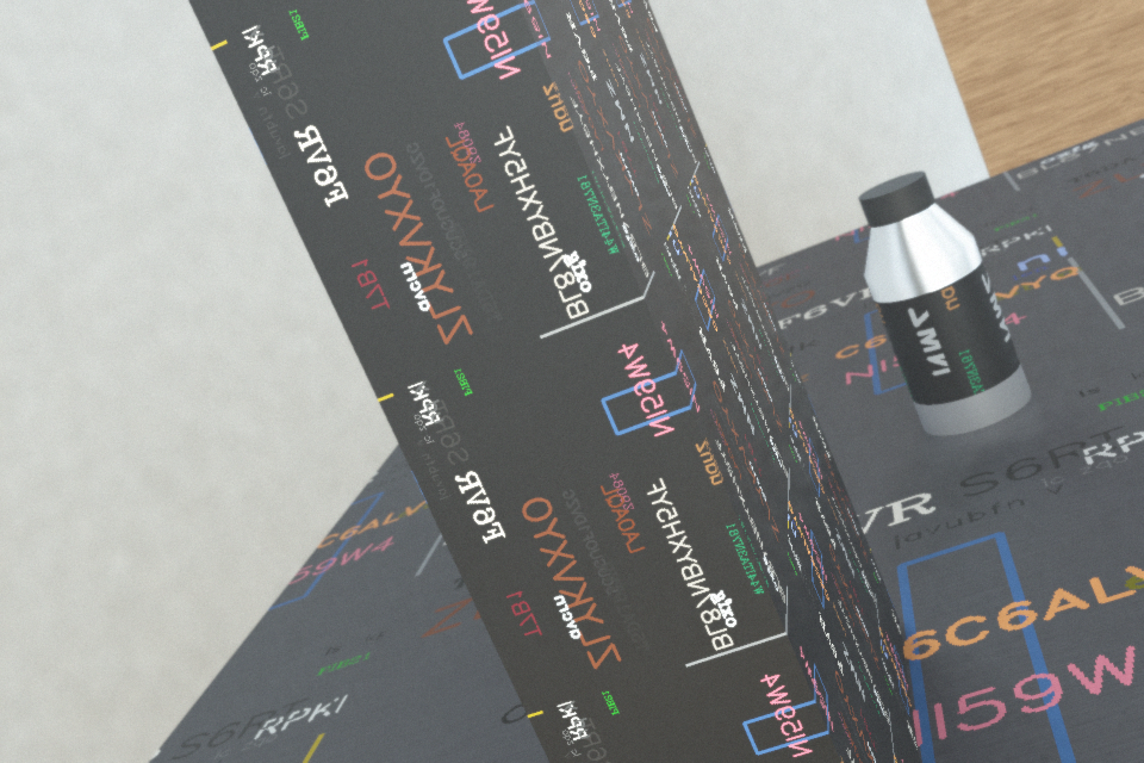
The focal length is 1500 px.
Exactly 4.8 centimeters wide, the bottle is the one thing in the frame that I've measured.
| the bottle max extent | 11.4 centimeters |
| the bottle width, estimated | 4.8 centimeters |
